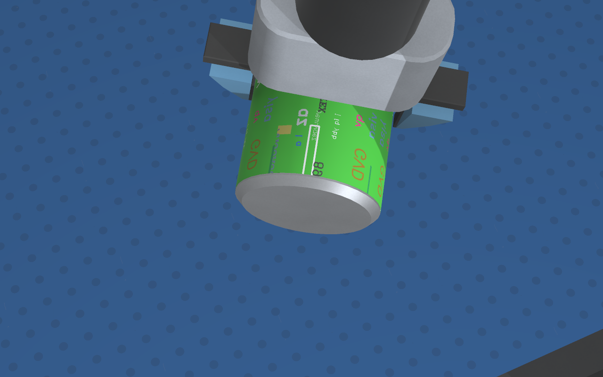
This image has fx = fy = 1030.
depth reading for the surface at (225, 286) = 154.8 cm
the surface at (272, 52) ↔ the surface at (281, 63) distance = 0.9 cm
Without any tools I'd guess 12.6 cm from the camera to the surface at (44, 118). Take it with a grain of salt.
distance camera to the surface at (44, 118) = 167.4 cm
